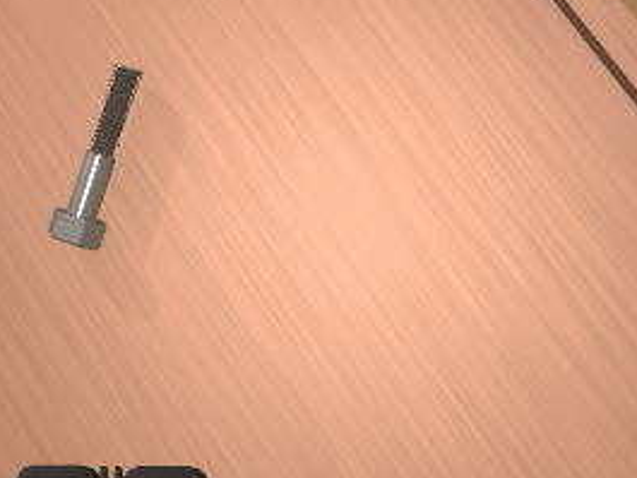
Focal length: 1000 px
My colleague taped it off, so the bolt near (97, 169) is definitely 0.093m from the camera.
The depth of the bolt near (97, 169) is 0.093m.
